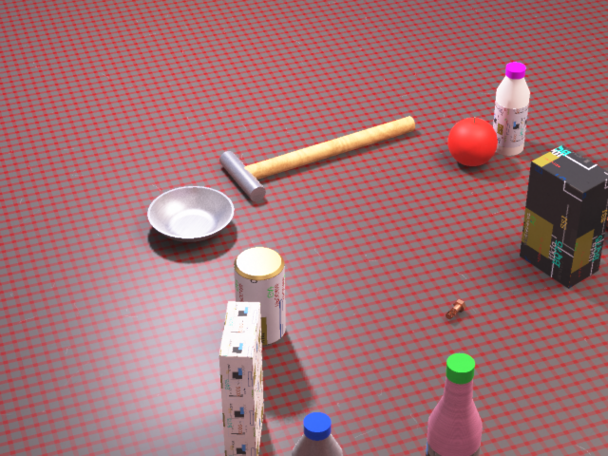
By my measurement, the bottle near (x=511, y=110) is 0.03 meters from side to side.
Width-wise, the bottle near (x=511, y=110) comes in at 0.03 meters.
